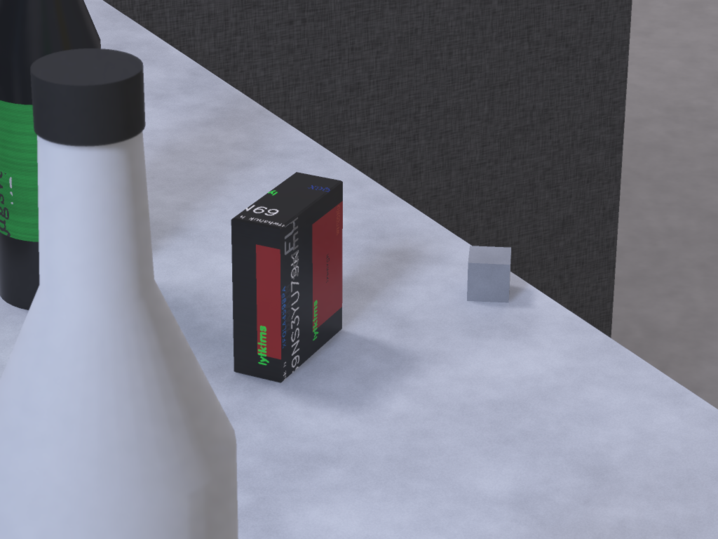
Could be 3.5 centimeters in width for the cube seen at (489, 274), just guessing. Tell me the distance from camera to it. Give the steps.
Real size ≈ 2.2 cm
Edges: (468, 273), (510, 275)
Size in pixels = √((510 − 468)² + (275 − 273)²) = 42 px
Focal length ≈ 2160 px
Depth = focal length × real size ÷ size in pixels = 2160 × 2.2 ÷ 42 = 113.1 cm
